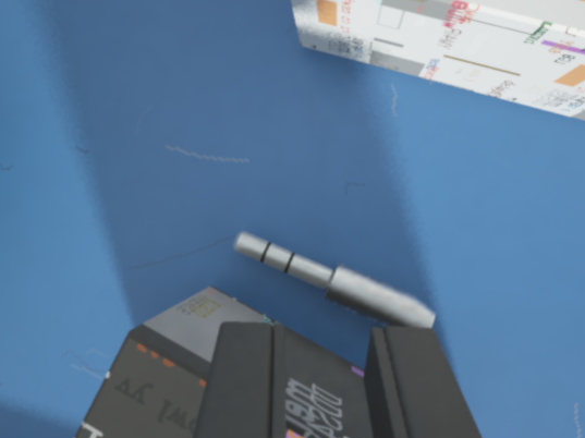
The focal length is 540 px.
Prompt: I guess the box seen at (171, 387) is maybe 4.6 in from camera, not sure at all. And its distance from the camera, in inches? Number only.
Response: 3.8

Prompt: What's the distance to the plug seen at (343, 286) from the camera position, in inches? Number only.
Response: 5.9

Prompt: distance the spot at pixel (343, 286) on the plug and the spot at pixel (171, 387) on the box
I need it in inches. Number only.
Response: 2.6

